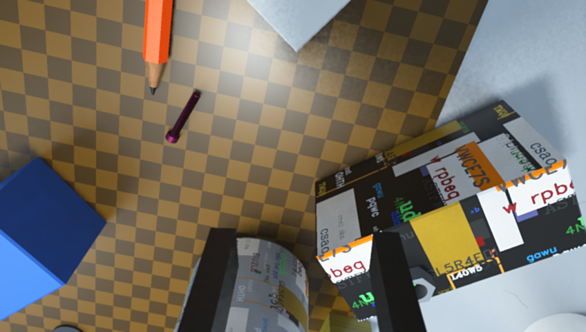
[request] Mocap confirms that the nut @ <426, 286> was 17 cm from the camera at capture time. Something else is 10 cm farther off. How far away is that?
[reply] 27 cm
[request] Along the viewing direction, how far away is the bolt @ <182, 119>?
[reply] About 20.4 cm
